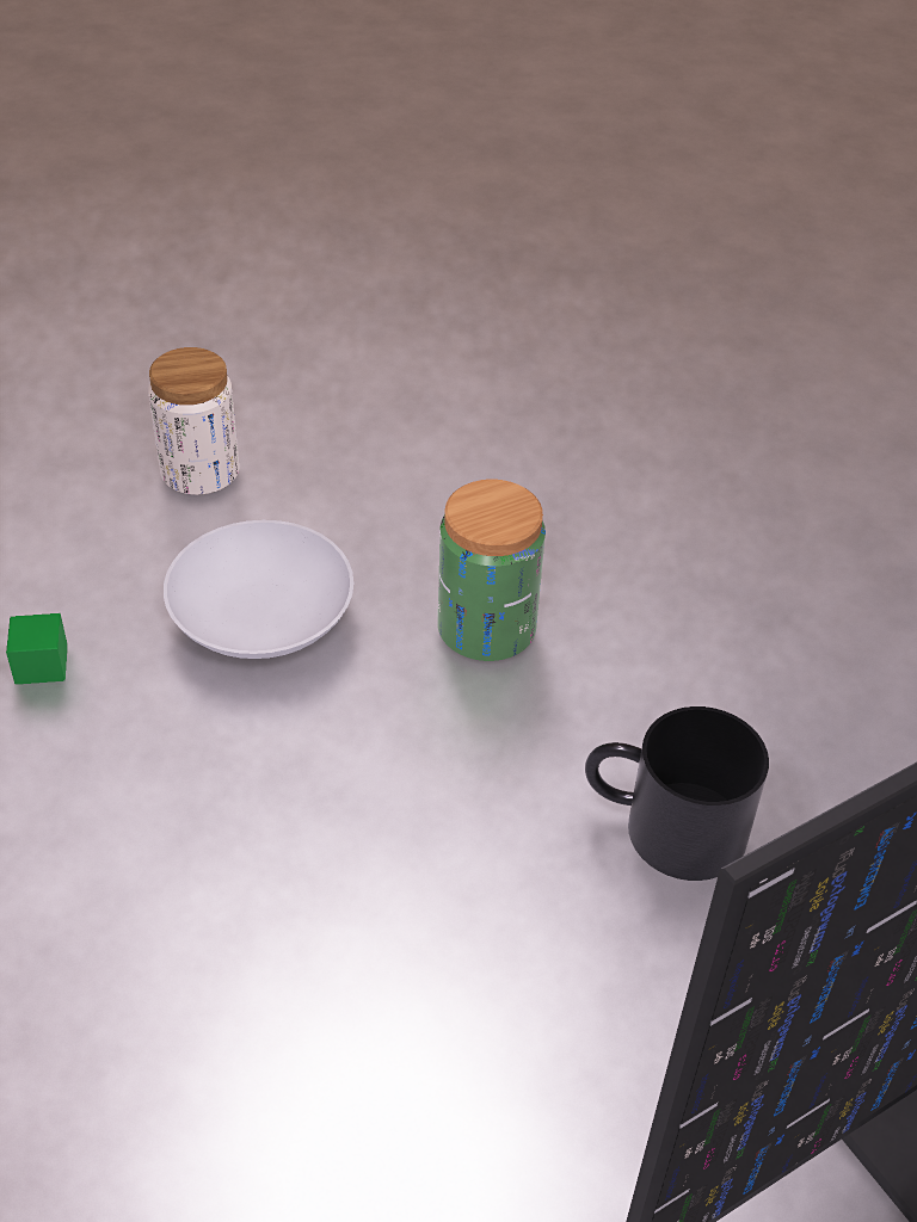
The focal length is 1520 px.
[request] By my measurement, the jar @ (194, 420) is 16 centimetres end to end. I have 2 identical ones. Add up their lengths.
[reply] 32 centimetres
